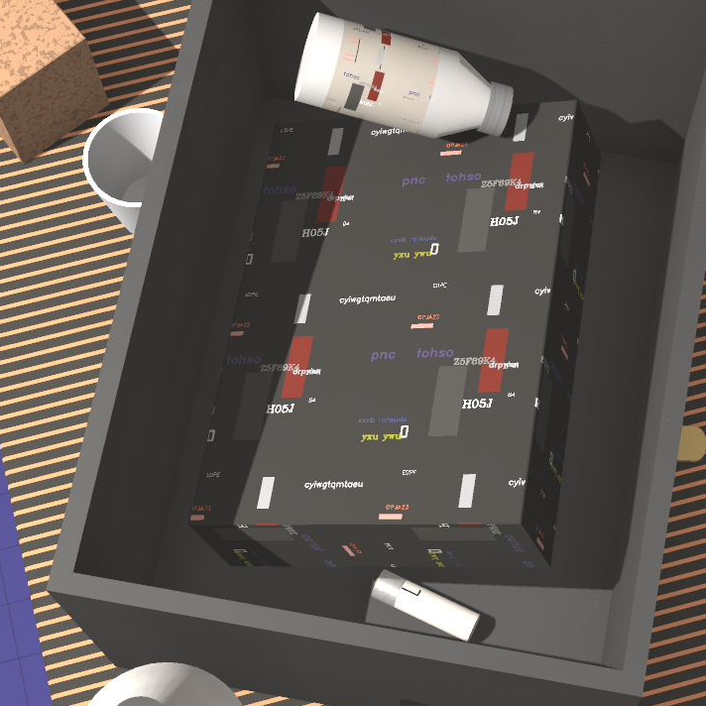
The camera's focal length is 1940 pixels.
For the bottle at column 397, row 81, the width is 0.05 m.
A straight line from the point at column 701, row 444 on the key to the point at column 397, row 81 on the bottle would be 0.3 m long.
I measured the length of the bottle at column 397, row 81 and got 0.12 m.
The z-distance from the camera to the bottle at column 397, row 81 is 1.06 m.
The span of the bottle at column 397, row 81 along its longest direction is 0.12 m.
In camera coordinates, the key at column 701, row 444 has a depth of 1.17 m.
